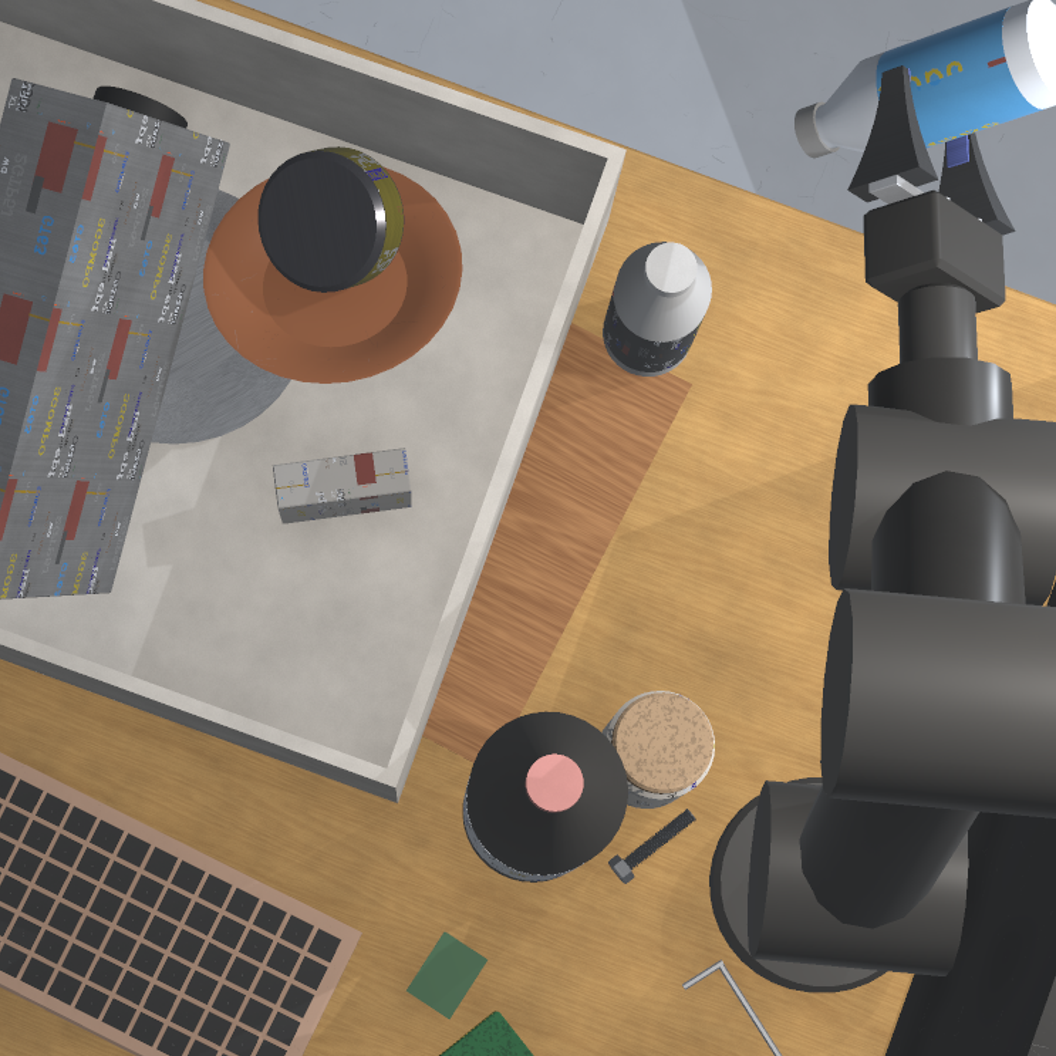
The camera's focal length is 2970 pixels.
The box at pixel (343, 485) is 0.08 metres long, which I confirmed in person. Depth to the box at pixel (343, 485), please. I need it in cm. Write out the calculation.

True span ≈ 8.0 cm (your figure)
Opposite edges: (276, 494), (408, 477)
Apparent span = √((408 − 276)² + (494 − 477)²) = 133 px
Depth = focal length × true span / apparent span = 2970 × 8.0 / 133 = 178.6 cm
